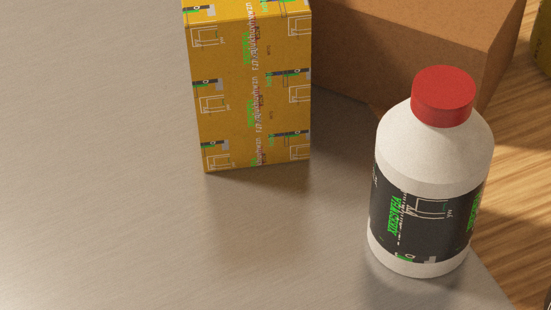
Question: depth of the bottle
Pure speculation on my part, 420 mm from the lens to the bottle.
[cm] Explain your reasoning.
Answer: True size ≈ 5.8 cm
Endpoints: (374, 157), (485, 184)
Size in pixels = √((485 − 374)² + (184 − 157)²) = 114 px
Focal length ≈ 870 px
Distance = focal length × true size / size in pixels = 870 × 5.8 / 114 = 44.3 cm
